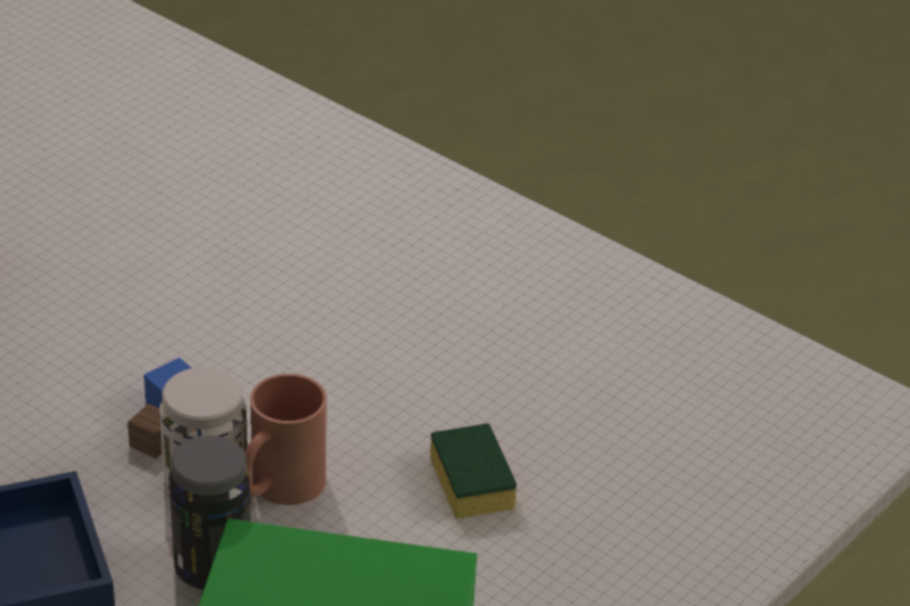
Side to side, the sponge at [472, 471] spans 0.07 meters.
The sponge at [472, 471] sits 2.27 meters from the camera.
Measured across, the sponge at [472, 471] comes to 0.07 meters.
